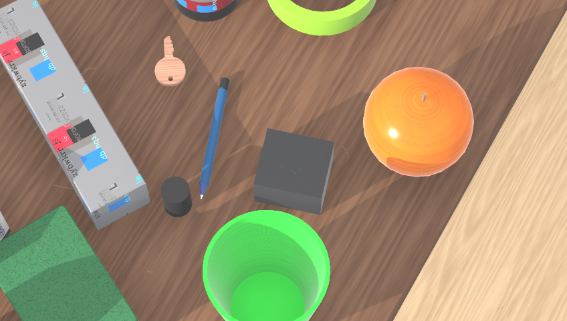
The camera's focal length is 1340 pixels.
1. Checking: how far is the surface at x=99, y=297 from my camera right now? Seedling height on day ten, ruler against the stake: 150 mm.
about 958 mm
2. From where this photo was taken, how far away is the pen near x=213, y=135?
about 1041 mm
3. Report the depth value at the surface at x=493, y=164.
about 2026 mm
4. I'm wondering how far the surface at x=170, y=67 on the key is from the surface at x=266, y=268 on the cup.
about 187 mm
